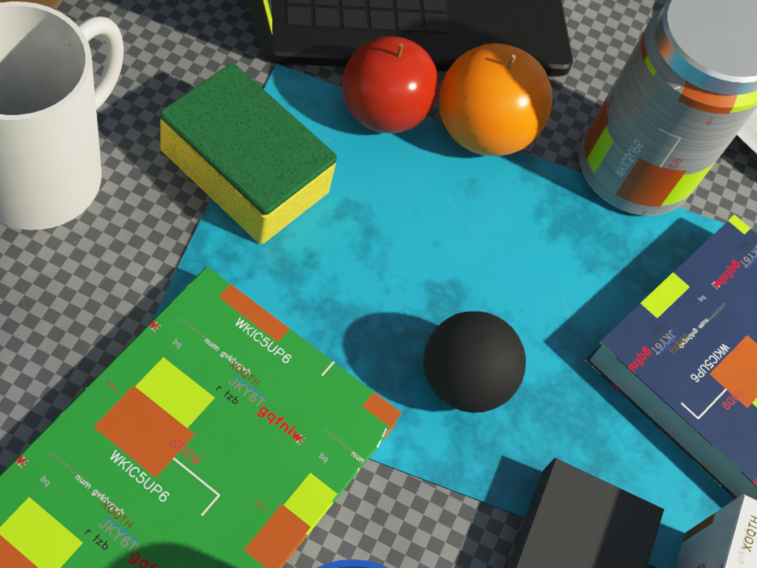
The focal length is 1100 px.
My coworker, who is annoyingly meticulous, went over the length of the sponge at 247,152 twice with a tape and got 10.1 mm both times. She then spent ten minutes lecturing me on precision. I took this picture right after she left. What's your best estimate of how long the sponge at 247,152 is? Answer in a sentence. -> Roughly 10.1 cm. The 10.1 mm figure must have the wrong number or unit.
